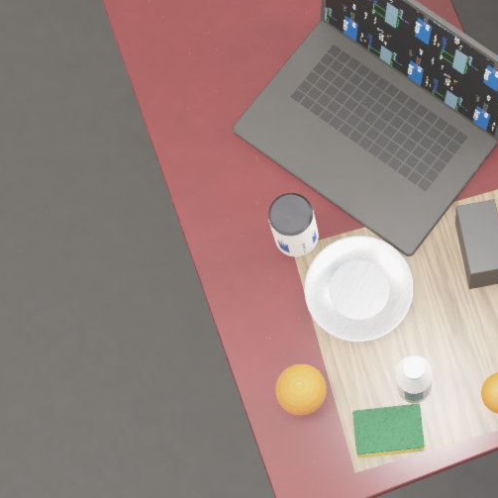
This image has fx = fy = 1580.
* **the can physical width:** 0.06 m.
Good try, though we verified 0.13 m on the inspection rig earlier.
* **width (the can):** 0.13 m.
